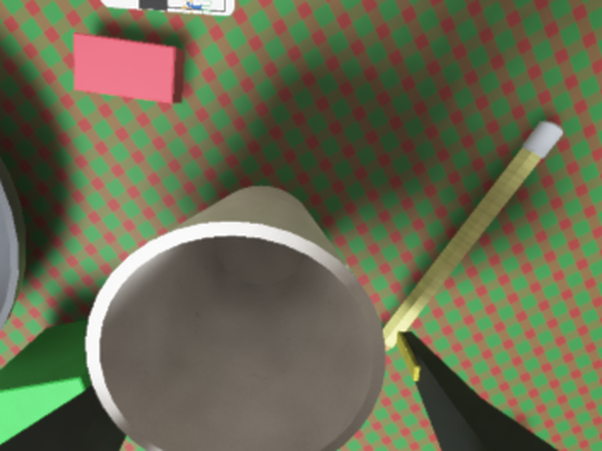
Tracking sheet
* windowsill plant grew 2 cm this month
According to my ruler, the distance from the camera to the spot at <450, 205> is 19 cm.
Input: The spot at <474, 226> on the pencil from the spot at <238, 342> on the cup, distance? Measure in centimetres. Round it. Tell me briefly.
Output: Straight line: 11 cm.
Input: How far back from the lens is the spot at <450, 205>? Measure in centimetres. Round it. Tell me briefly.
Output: 19 cm.
